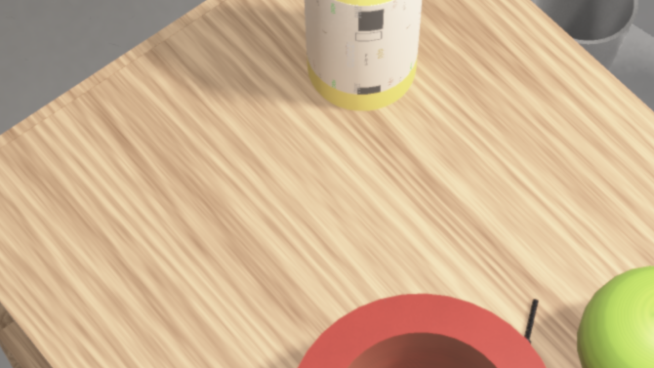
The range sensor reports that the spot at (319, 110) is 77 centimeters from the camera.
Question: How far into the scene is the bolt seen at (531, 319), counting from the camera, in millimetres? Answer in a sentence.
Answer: The camera is separated from the bolt seen at (531, 319) by 703 mm.

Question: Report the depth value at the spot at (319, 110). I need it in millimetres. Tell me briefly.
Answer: The depth at the spot at (319, 110) is 770 mm.

